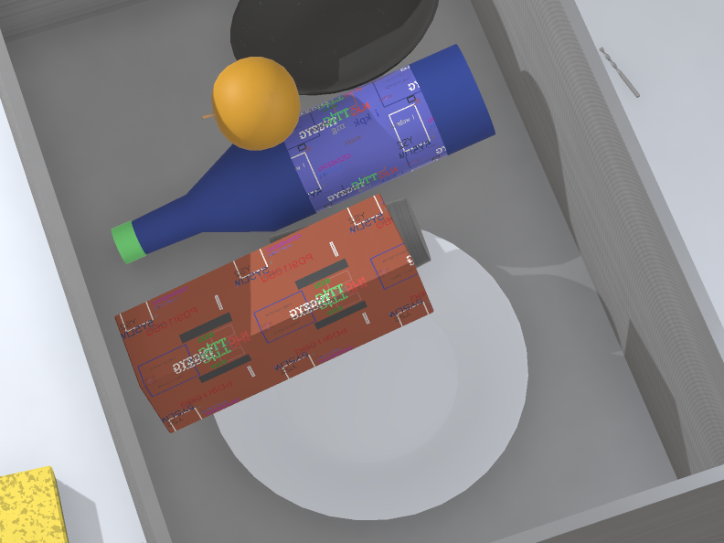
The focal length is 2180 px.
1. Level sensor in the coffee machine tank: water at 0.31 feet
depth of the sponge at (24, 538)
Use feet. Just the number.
5.2
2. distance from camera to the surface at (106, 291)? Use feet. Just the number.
5.5
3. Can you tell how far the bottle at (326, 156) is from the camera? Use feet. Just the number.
5.4
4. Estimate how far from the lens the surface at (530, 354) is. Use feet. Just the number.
5.5
